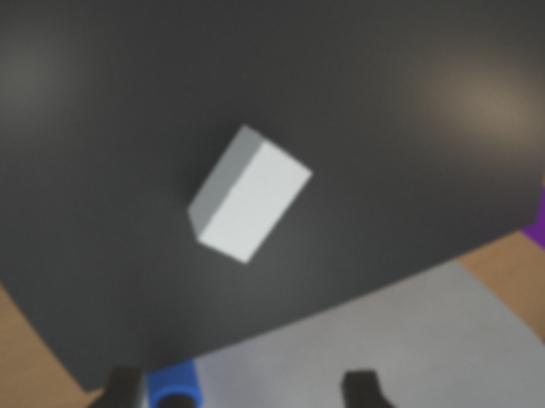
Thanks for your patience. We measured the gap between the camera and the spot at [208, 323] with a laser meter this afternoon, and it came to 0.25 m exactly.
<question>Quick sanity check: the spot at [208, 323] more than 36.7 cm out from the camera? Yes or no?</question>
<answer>No</answer>
